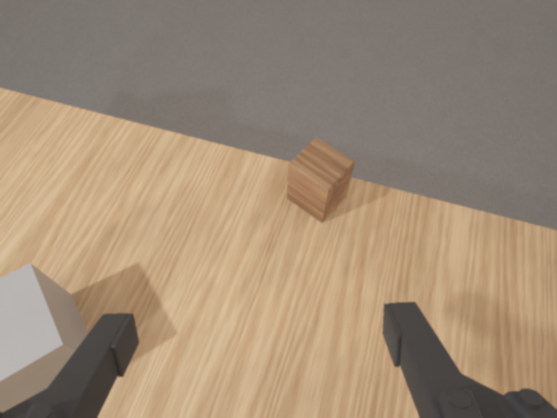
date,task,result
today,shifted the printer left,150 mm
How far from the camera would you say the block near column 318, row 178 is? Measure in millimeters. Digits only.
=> 282
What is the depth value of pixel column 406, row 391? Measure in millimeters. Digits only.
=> 259
